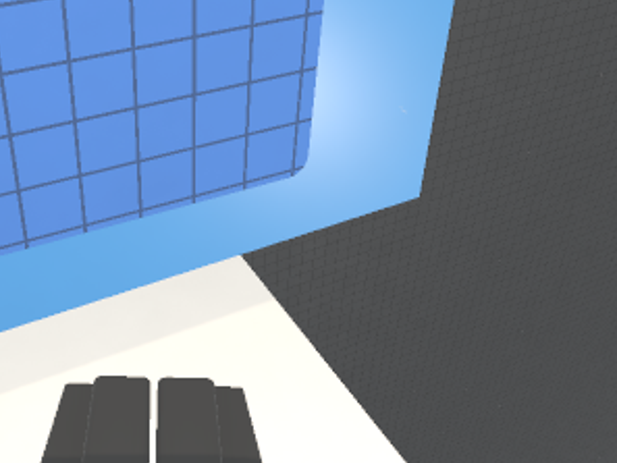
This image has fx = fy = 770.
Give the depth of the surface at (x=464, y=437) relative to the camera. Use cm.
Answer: About 271.1 centimetres.
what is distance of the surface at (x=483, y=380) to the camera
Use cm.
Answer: That's 255 centimetres.
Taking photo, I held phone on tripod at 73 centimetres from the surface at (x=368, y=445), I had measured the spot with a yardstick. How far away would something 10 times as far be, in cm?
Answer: That comes to 730 centimetres.
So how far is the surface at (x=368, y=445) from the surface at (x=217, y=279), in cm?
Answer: Straight line: 25.7 centimetres.
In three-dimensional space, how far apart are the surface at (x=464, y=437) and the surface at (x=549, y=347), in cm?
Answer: Straight line: 39.8 centimetres.
